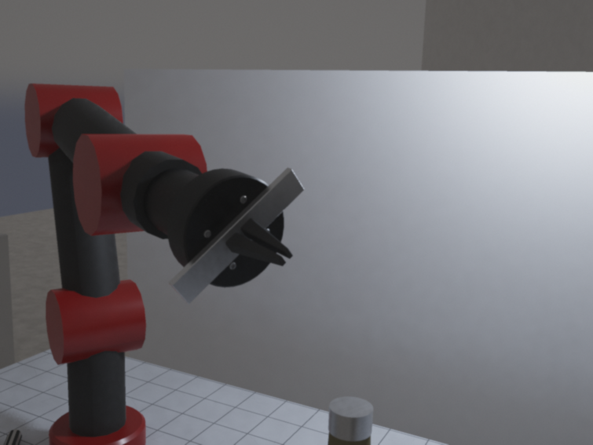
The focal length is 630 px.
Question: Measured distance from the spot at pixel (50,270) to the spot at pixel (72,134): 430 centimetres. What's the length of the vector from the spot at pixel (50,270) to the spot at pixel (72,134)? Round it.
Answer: 430 centimetres

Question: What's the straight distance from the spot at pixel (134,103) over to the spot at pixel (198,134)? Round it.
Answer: 19 centimetres

